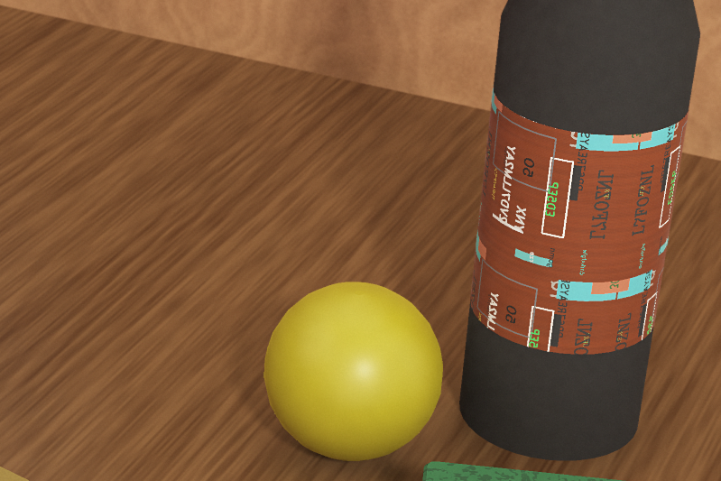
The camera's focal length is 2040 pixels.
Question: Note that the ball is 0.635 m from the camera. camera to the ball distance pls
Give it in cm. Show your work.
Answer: Distance from the camera = 63.5 cm (as stated)
So the depth is 63.5 cm.
